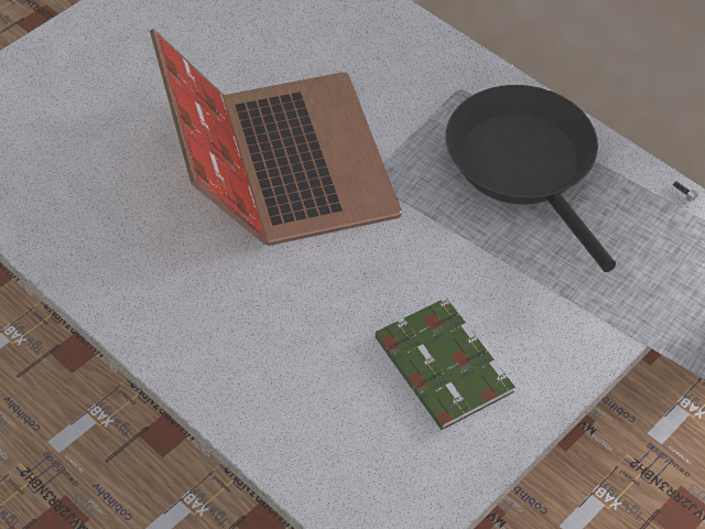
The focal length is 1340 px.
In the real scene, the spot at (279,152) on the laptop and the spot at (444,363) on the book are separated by 1.5 feet, point to point.
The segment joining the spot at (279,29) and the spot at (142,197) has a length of 1.4 feet.
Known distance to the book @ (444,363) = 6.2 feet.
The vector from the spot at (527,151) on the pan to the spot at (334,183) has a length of 1 foot.
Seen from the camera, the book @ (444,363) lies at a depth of 6.2 feet.
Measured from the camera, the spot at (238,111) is 7.2 feet away.
